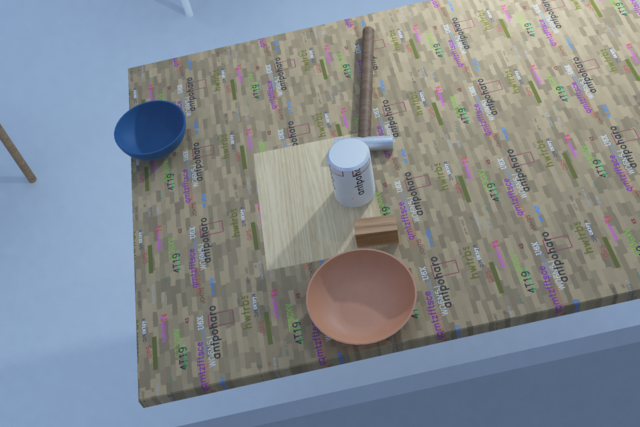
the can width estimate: 0.07m.
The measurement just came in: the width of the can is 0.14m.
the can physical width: 0.14m.
